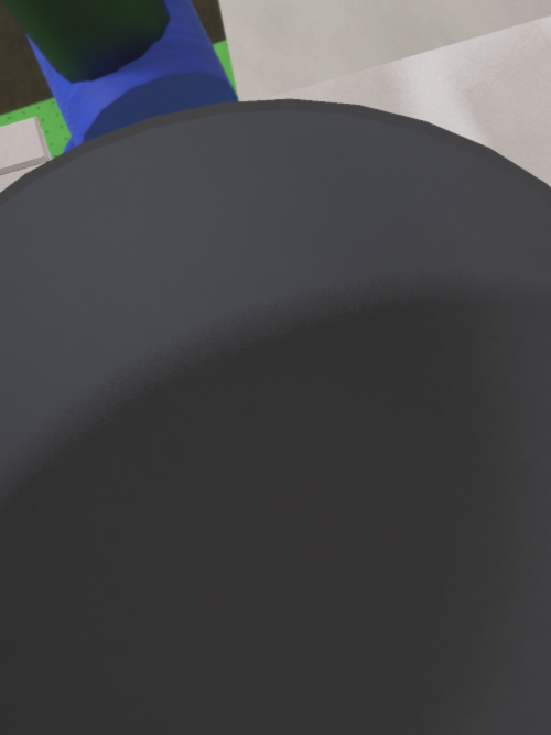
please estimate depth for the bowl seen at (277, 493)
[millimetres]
543

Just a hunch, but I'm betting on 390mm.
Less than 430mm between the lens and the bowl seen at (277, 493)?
nope

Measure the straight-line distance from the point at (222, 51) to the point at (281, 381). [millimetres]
833

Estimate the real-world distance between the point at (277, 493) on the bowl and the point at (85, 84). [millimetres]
649

